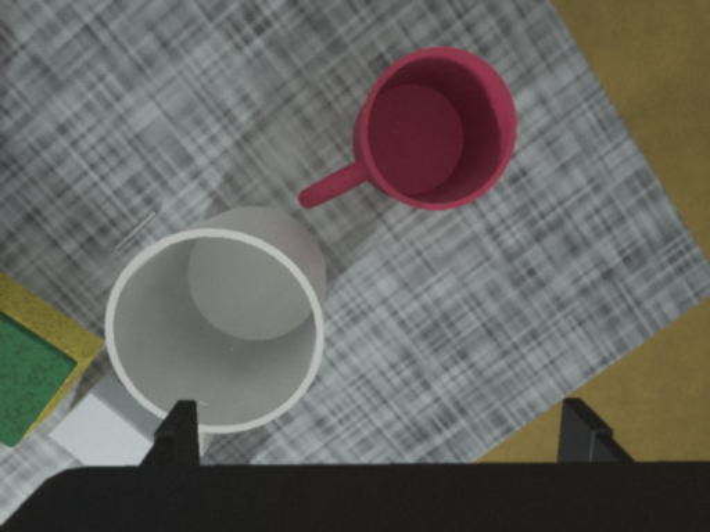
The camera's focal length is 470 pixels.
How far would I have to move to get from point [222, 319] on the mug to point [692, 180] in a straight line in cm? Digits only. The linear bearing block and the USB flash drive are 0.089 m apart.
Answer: 122.3
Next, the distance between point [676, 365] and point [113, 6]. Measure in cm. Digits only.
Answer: 140.6
